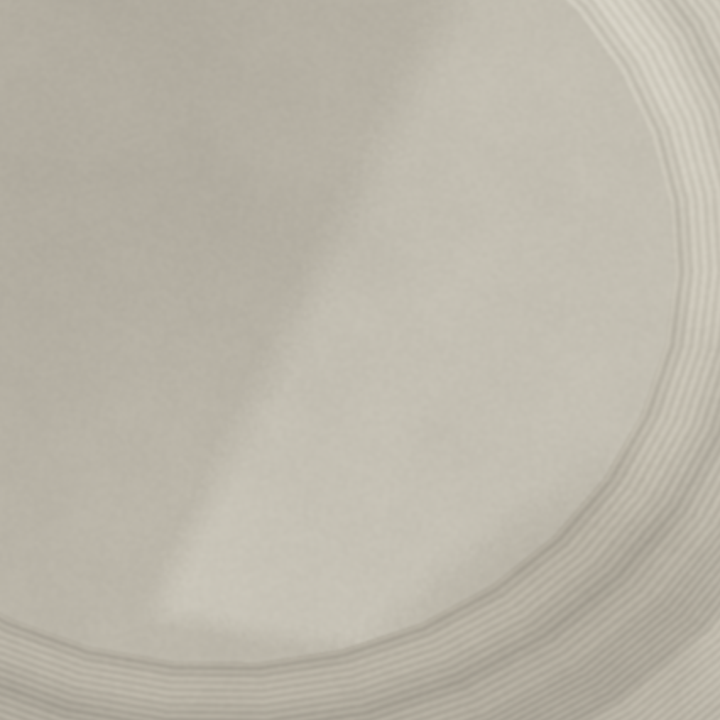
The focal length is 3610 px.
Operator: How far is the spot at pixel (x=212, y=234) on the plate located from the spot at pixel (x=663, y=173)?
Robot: 52 millimetres
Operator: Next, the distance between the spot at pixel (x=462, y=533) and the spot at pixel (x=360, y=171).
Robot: 46 millimetres
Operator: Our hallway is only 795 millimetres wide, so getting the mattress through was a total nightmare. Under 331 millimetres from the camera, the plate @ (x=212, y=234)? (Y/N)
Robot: N
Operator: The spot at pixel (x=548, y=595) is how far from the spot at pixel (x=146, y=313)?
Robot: 55 millimetres
